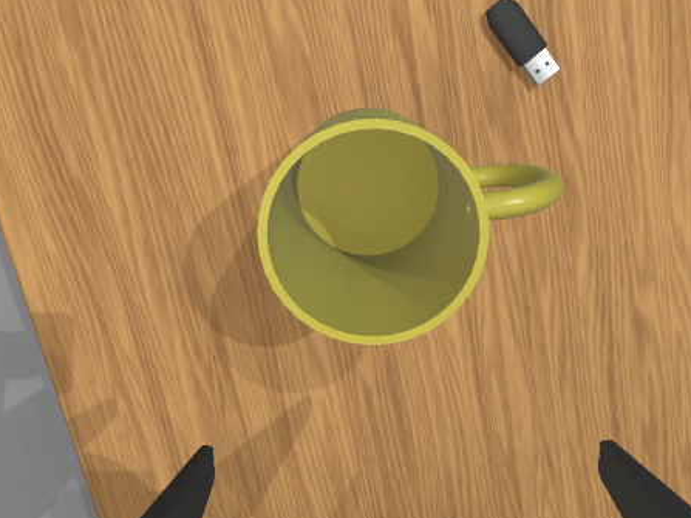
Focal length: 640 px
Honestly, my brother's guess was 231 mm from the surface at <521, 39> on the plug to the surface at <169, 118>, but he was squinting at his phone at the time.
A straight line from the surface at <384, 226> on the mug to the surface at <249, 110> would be 84 mm long.
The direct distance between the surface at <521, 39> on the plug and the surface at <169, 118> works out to 165 mm.
